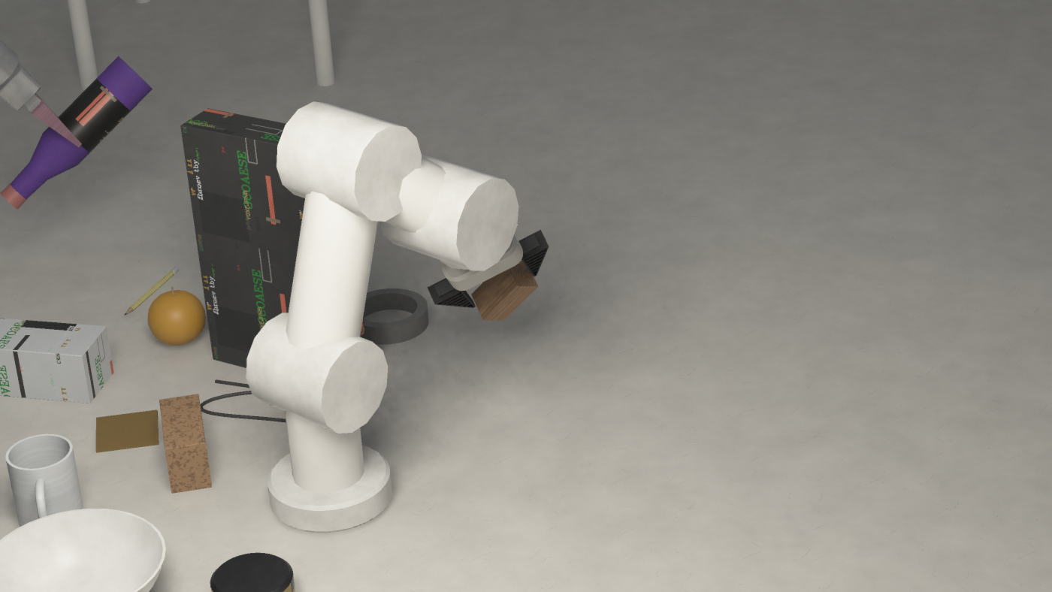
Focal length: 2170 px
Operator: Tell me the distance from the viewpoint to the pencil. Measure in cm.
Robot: 283 cm
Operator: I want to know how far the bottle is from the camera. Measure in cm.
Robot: 275 cm
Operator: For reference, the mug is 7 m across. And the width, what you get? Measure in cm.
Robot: Roughly 7 cm. The 7 m figure must have the wrong number or unit.
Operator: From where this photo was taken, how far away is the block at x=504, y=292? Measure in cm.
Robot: 252 cm
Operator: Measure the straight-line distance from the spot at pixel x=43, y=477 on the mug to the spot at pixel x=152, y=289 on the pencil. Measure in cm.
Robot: 55 cm
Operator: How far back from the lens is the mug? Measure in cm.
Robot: 232 cm
